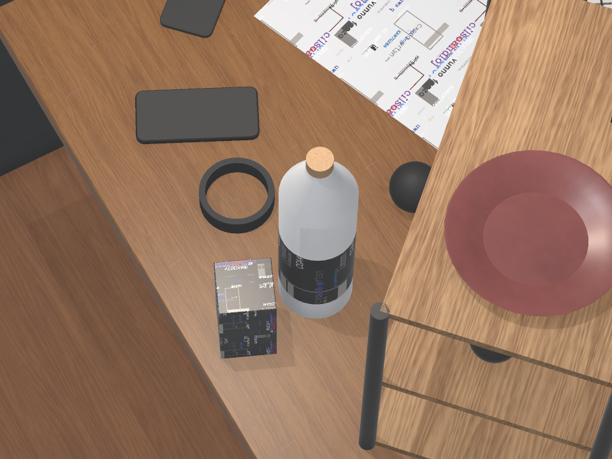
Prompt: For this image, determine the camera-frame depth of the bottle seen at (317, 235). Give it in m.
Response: 2.46 m

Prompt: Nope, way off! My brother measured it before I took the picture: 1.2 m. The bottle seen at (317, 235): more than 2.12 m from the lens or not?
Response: no

